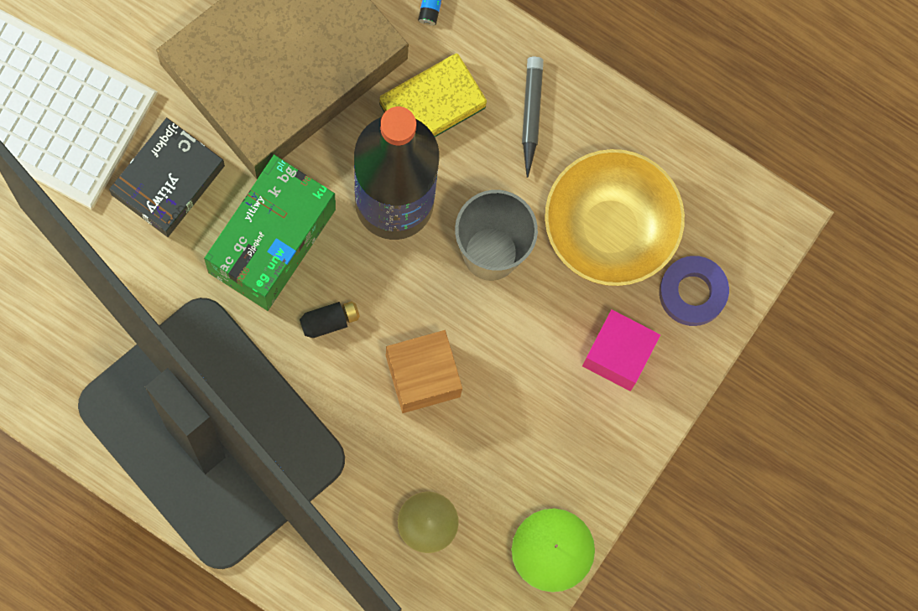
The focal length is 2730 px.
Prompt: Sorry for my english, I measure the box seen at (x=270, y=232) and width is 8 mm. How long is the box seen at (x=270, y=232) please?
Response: 13 cm.

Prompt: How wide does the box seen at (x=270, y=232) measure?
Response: I think there's been a mix-up: it looks like 8 cm, not 8 mm.

